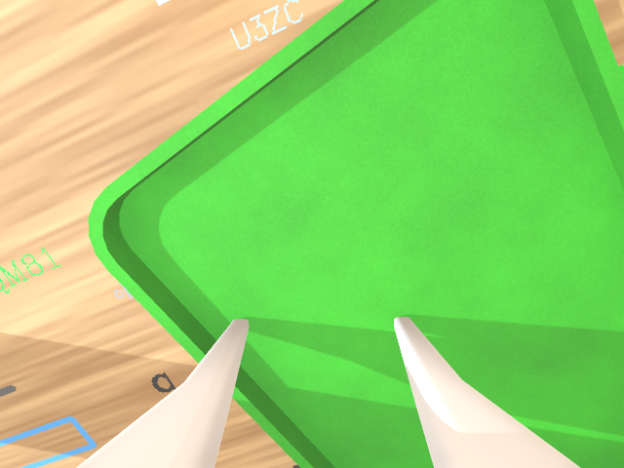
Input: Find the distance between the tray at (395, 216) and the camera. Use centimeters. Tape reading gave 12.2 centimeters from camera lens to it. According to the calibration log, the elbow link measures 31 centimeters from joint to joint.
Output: The stated value is 12.2 centimeters.
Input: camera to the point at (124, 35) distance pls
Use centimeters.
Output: 10.7 centimeters.
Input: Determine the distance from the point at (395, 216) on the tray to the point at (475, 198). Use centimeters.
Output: I get 2.5 centimeters.
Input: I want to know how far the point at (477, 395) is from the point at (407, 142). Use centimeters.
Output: 7.1 centimeters
